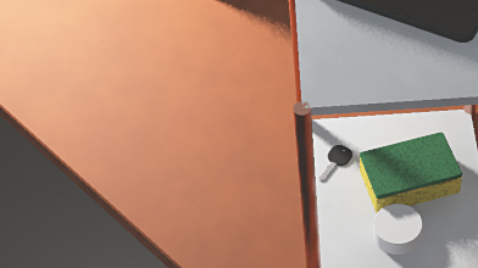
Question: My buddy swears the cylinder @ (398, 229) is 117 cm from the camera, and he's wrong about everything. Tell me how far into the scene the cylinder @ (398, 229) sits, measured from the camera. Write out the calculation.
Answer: Physical span: about 4.9 cm
Endpoints: (373, 229), (421, 229)
Span in the image = 421 - 373 = 48 px
Focal length: about 1140 px
Depth = focal length * physical span / span in the image = 1140 * 4.9 / 48 = 116.4 cm
